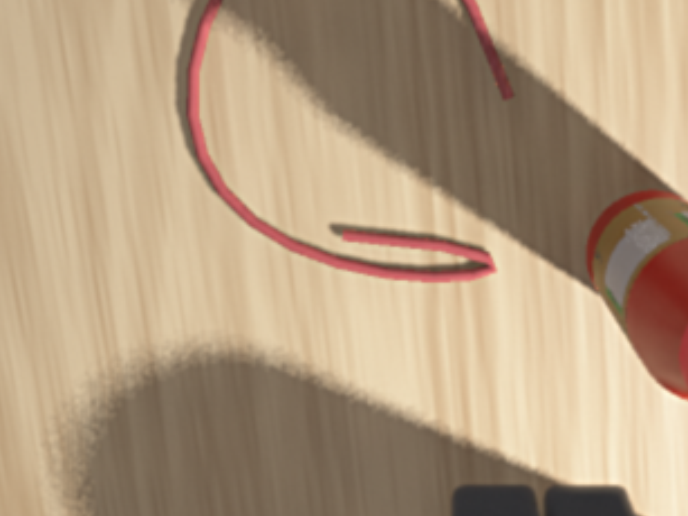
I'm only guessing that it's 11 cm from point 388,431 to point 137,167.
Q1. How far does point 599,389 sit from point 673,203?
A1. Around 7 cm, point to point.

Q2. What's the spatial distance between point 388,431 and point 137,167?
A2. Around 12 cm.

